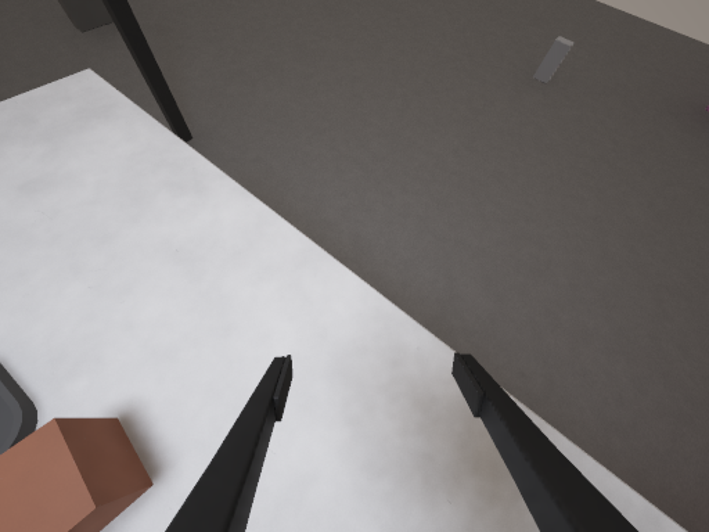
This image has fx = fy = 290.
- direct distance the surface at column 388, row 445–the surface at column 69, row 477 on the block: 18 cm
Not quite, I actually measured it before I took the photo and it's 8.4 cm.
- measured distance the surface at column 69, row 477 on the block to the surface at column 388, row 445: 8.4 cm
